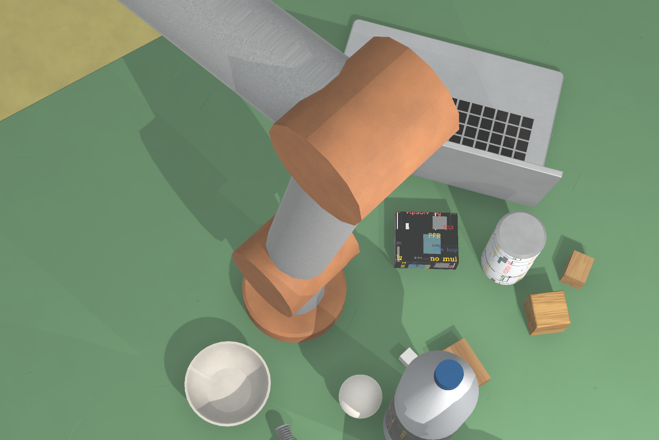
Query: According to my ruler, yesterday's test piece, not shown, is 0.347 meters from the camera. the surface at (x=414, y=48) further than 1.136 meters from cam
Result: yes
